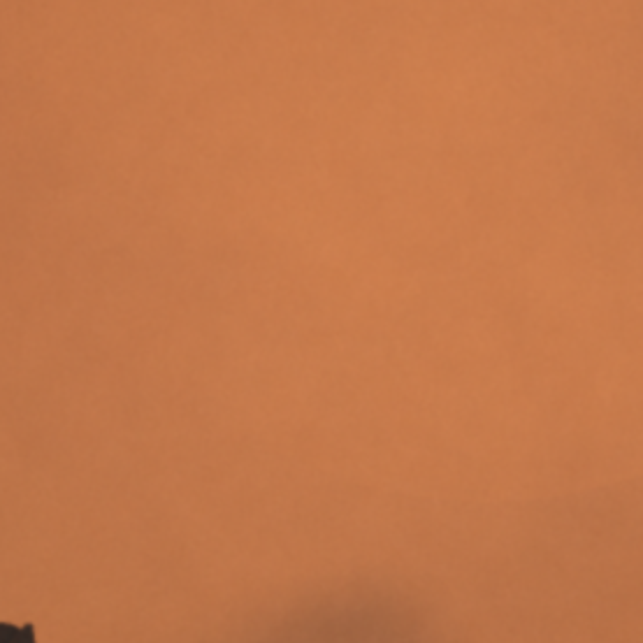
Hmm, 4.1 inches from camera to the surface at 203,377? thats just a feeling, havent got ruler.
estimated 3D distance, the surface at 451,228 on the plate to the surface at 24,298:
2.4 inches.
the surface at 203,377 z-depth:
5 inches.
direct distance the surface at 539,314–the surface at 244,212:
1.8 inches.
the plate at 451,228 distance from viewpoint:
4.6 inches.
